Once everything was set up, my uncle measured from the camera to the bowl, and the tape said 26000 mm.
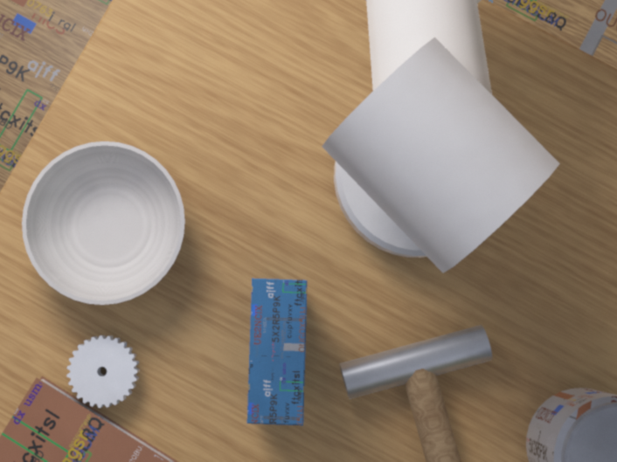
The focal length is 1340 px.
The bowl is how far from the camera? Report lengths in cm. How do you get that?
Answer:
26000 mm can't be right, so I'll go by the picture.
True size ~ 12.0 cm
Edge pixels: (46, 280), (161, 165)
Size in pixels = sqrt((161 - 46)**2 + (280 - 165)**2) = 163 px
Distance from the camera = focal length * true size / size in pixels = 1340 * 12.0 / 163 = 98.7 cm
